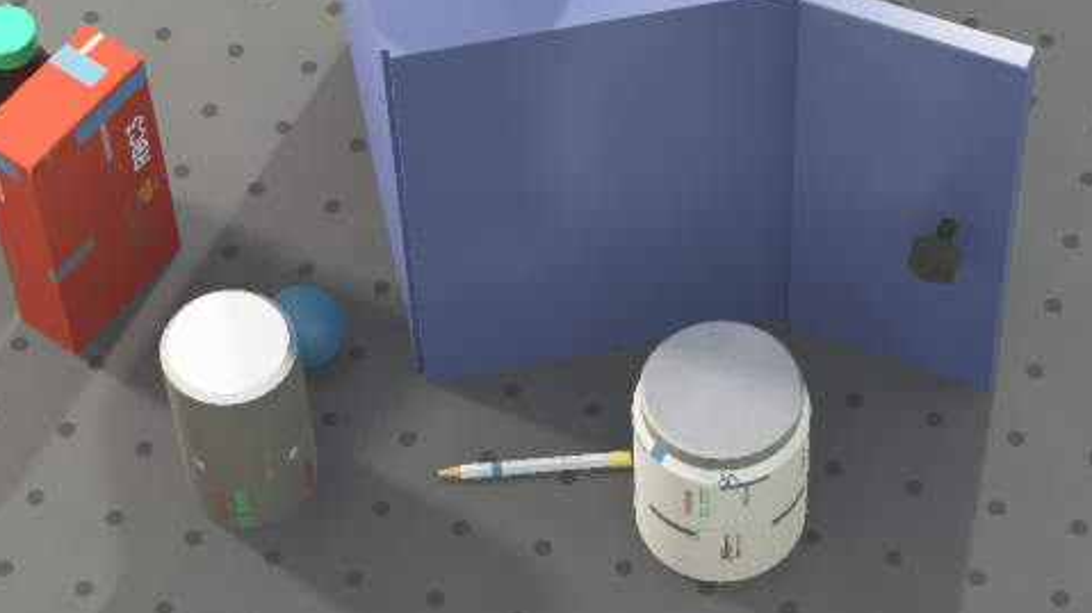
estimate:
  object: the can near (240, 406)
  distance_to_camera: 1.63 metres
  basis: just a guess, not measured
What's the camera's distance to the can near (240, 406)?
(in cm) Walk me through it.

Physical size ≈ 6.5 cm
Edges: (173, 419), (306, 397)
Size in the image = √((306 - 173)² + (419 - 397)²) = 135 px
Focal length ≈ 3700 px
Depth = focal length · physical size / size in the image = 3700 · 6.5 / 135 = 178.1 cm
